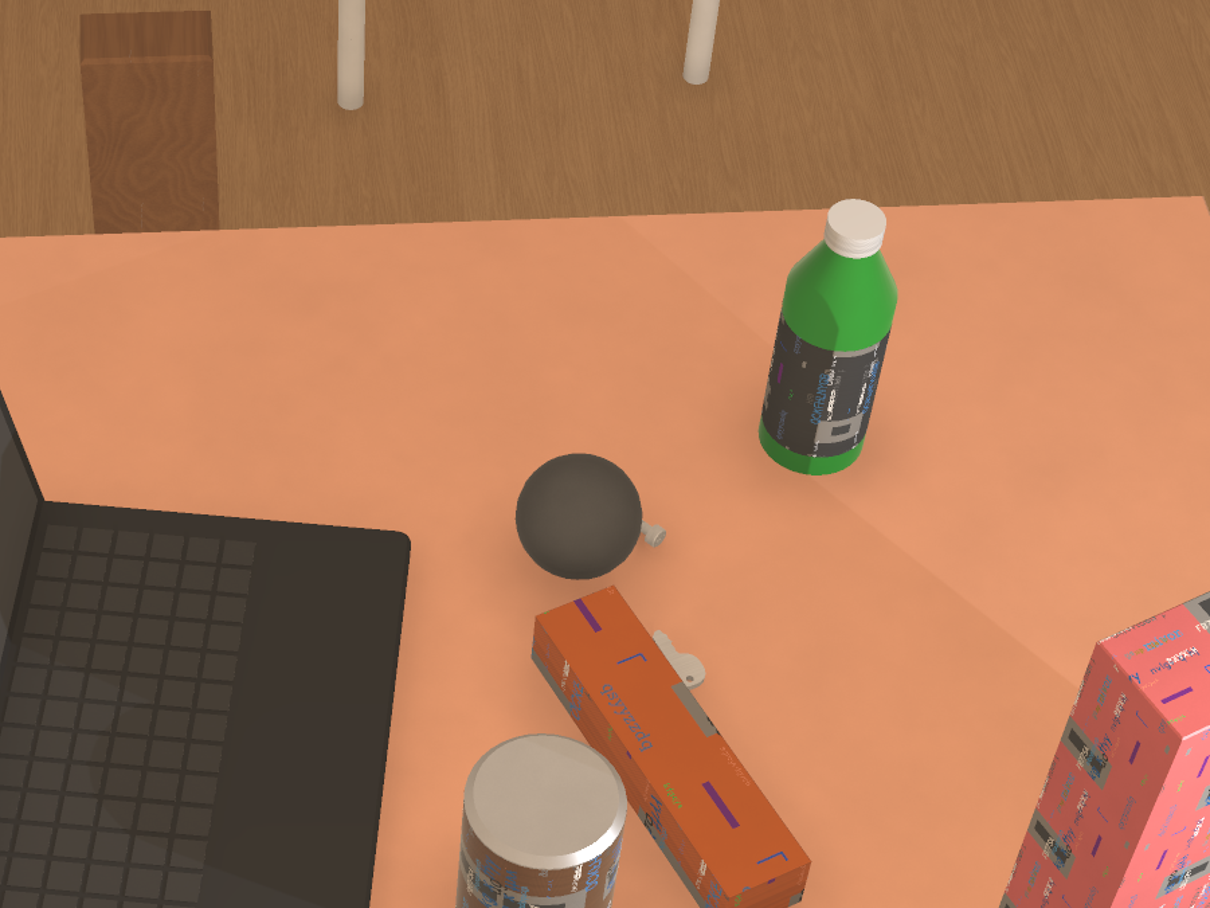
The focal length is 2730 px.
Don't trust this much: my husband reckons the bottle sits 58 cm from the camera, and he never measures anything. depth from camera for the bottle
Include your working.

Physical size ~ 5.8 cm
Edge pixels: (778, 324), (885, 348)
Size in the image = sqrt((885 - 778)**2 + (348 - 324)**2) = 110 px
Depth = focal length * physical size / size in the image = 2730 * 5.8 / 110 = 143.9 cm
